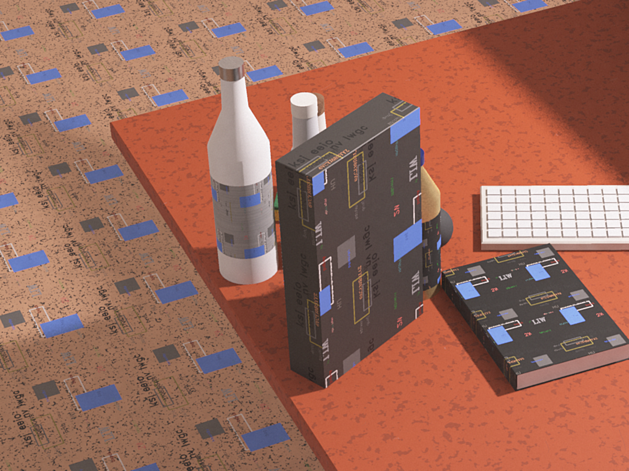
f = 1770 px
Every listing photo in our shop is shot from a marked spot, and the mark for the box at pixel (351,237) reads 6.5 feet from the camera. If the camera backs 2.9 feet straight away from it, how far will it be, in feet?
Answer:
9.4 feet
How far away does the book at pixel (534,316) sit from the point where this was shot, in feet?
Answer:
6.9 feet
